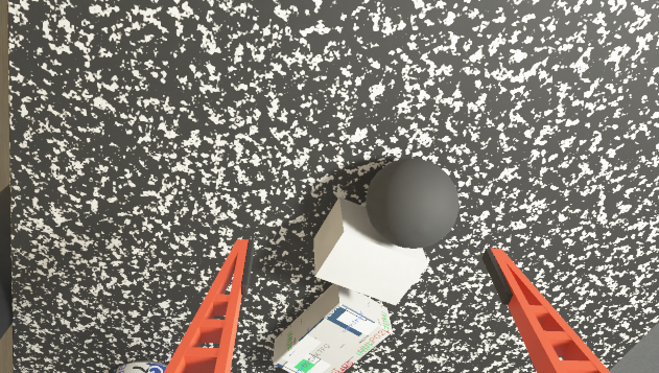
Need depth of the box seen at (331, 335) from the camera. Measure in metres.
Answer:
0.345 metres
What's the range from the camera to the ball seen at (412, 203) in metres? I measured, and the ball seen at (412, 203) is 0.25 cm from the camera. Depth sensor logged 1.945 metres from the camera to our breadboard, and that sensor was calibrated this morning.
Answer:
That 0.25 cm doesn't fit this picture. I'd estimate 0.252 metres.
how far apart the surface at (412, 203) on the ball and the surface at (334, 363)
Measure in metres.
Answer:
0.179 metres
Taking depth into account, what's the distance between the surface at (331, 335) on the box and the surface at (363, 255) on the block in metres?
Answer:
0.096 metres
